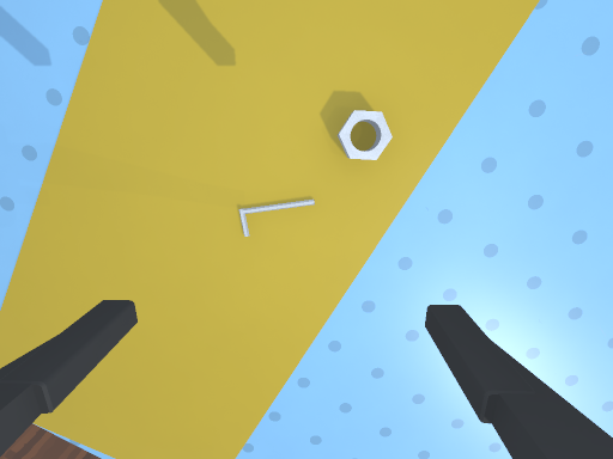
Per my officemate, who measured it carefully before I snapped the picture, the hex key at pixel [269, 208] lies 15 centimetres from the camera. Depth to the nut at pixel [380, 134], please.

13.4 centimetres.

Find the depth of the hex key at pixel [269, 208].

15 centimetres.

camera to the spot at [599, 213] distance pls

15 centimetres.

